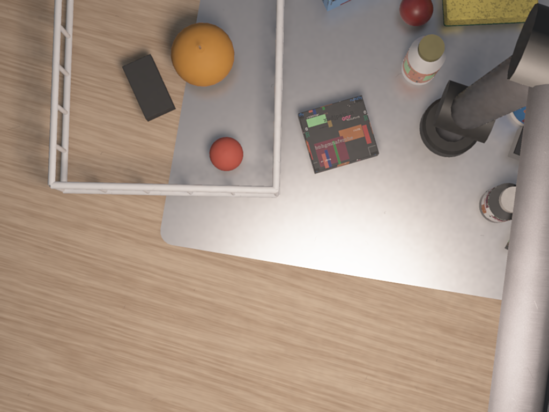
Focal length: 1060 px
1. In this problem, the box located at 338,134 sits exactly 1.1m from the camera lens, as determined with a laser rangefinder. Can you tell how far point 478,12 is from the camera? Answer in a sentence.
The camera sees point 478,12 at a depth of 1.1m.
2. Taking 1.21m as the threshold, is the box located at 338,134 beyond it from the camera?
Nope
